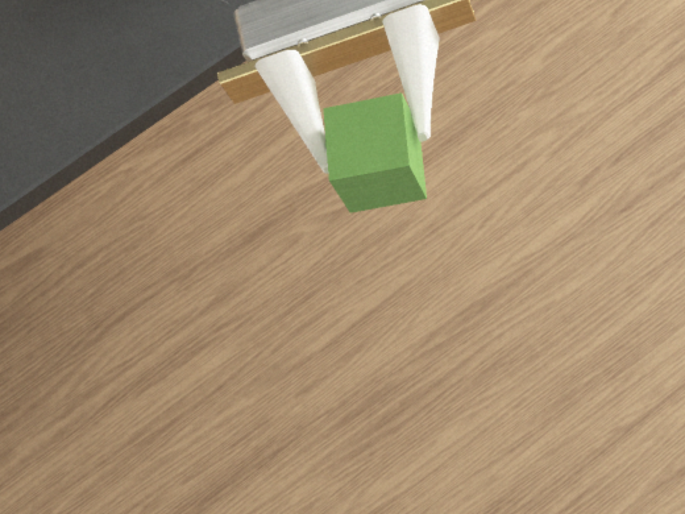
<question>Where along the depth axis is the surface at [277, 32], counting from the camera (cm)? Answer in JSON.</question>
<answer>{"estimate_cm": 66.4}</answer>
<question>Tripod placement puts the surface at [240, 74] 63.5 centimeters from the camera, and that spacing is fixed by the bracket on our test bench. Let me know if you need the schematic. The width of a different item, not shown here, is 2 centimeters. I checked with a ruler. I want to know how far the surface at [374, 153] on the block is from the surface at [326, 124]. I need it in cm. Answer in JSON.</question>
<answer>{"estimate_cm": 2.5}</answer>
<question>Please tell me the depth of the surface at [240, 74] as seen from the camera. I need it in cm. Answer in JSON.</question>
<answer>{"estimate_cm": 63.5}</answer>
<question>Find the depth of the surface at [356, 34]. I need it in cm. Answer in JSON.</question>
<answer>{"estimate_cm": 62.7}</answer>
